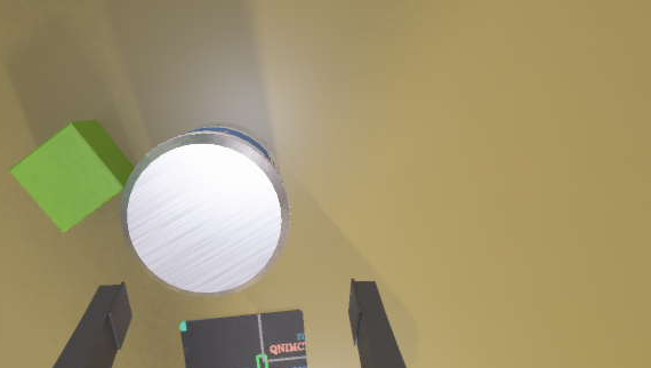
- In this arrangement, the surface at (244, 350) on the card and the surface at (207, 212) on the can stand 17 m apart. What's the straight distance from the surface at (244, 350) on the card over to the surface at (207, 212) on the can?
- About 16.6 cm, going by the photo. Is 17 m a typo?
